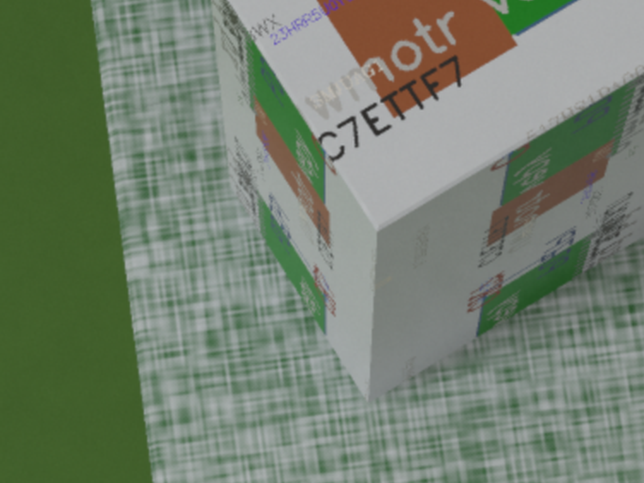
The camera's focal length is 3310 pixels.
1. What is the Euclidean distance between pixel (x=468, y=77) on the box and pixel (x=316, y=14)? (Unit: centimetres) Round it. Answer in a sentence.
From pixel (x=468, y=77) on the box to pixel (x=316, y=14) it is 3 cm.
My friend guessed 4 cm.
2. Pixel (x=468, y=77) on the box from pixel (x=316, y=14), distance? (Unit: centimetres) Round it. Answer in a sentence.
In the real scene, pixel (x=468, y=77) on the box and pixel (x=316, y=14) are separated by 3 cm, point to point.
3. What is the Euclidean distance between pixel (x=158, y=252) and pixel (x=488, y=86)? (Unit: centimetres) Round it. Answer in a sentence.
The direct distance between pixel (x=158, y=252) and pixel (x=488, y=86) works out to 18 cm.
